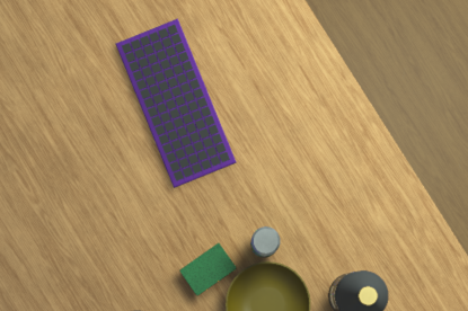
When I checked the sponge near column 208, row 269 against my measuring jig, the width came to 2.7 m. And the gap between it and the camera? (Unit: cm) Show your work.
2.7 m can't be right, so I'll go by the picture.
Physical span: about 6.0 cm
Endpoints: (198, 256), (217, 282)
Span in pixels = sqrt((217 - 198)^2 + (282 - 256)^2) = 32 px
Focal length: about 1240 px
Depth = focal length * physical span / span in pixels = 1240 * 6.0 / 32 = 232.5 cm
